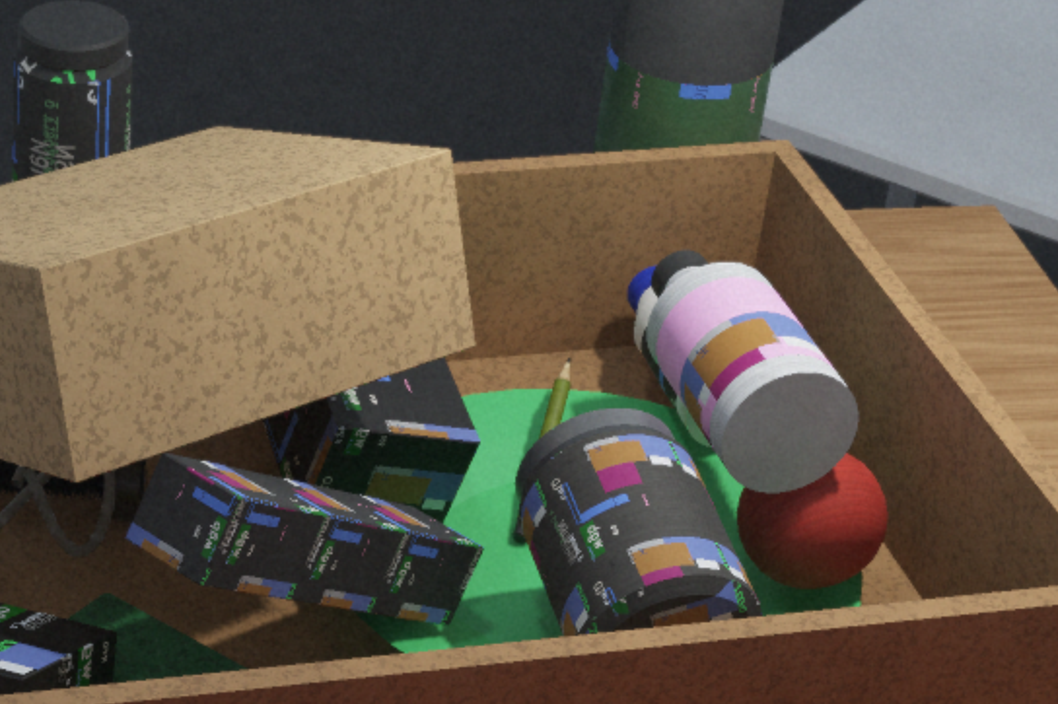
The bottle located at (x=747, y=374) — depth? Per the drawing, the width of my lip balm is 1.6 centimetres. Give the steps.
Real size ~ 6.5 cm
Edge pixels: (684, 406), (802, 327)
Apparent size = sqrt((802 - 684)**2 + (406 - 327)**2) = 142 px
Focal length ~ 2780 px
Distance = focal length * real size / apparent size = 2780 * 6.5 / 142 = 127.3 cm
